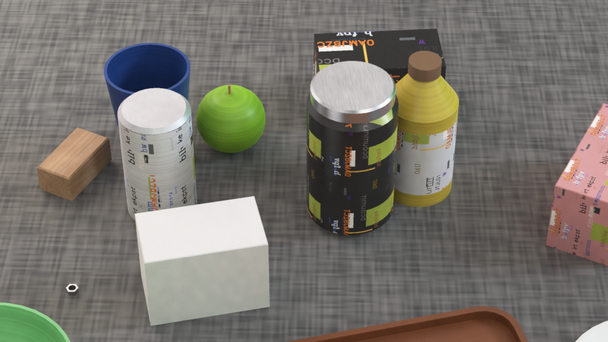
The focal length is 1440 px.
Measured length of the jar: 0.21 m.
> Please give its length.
0.21 m.
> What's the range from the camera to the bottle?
1.7 m.
